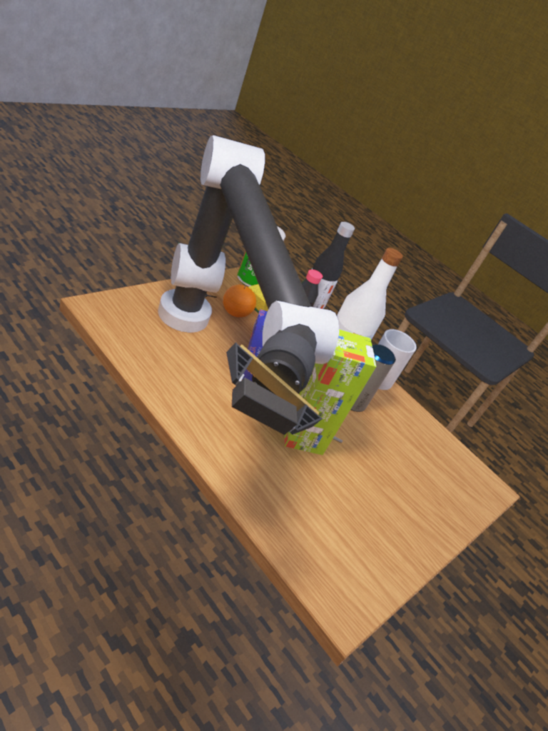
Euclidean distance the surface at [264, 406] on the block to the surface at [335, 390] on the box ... 29.2 centimeters.
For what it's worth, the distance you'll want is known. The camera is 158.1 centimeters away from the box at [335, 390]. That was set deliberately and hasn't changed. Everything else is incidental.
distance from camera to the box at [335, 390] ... 158.1 centimeters.
